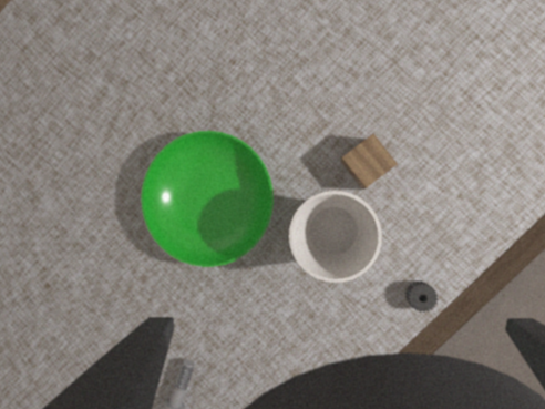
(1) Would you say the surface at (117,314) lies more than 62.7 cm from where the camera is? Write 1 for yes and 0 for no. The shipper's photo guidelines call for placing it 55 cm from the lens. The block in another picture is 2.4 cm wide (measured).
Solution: 0
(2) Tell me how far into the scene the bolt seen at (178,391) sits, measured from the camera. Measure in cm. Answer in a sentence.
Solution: The depth is 49.6 cm.
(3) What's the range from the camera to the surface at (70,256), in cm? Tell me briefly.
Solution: Somewhere near 53.6 cm.
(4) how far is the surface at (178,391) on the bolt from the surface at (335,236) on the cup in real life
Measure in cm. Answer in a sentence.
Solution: I get 26.3 cm.
